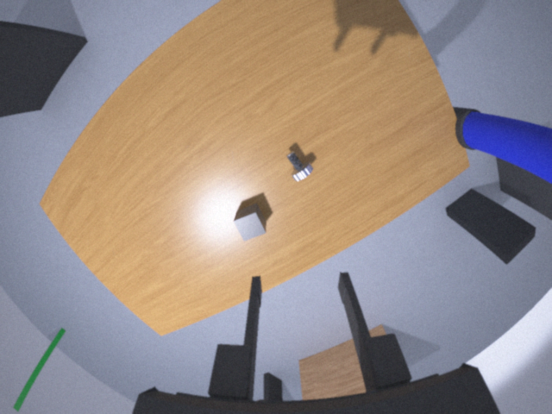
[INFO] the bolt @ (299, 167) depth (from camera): 39 cm
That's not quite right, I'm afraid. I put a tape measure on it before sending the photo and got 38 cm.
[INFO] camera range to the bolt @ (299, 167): 38 cm
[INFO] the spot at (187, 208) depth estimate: 43 cm
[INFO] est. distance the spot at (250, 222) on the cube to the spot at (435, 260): 172 cm
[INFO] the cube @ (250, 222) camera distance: 40 cm
